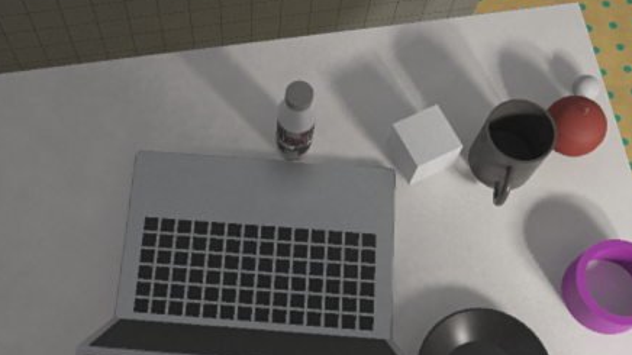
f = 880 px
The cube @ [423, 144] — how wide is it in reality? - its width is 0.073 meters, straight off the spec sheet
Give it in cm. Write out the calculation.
True size = 7.3 cm (your figure)
So the width is 7.3 cm.
